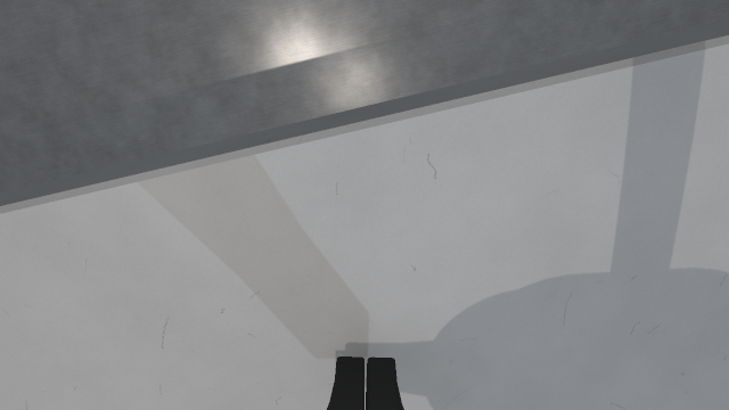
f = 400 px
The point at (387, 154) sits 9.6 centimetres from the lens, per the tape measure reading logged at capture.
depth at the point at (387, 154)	9.6 centimetres.
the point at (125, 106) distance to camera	67.4 centimetres.
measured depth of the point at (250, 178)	9.8 centimetres.
